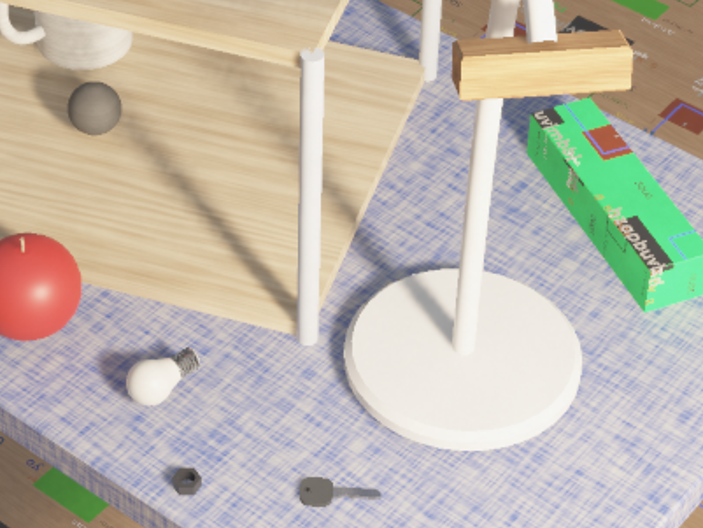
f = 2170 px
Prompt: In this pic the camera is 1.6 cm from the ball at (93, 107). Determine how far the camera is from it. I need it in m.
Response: I think there's been a mix-up: it looks like 1.57 m, not 1.6 cm.

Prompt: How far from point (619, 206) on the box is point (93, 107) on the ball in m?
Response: about 0.38 m

